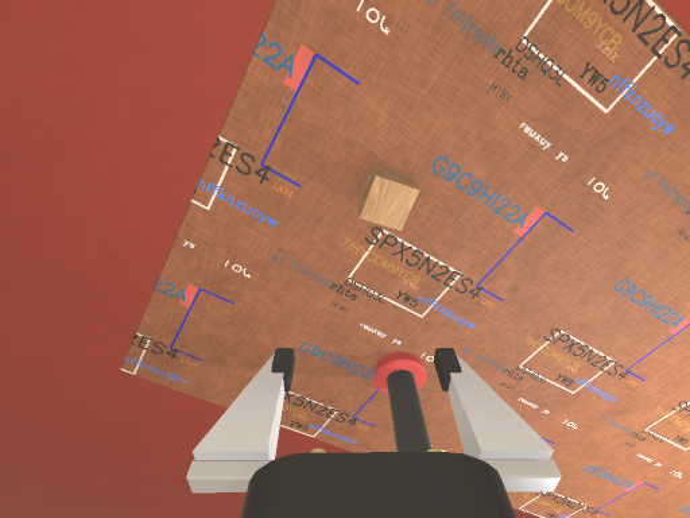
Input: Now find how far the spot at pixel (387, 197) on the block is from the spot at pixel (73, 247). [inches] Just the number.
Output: 57.7
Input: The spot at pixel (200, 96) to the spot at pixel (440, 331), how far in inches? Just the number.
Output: 40.6
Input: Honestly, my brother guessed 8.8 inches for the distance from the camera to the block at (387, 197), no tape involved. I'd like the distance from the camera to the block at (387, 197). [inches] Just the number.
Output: 16.1
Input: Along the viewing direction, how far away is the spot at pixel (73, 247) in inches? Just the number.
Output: 54.1
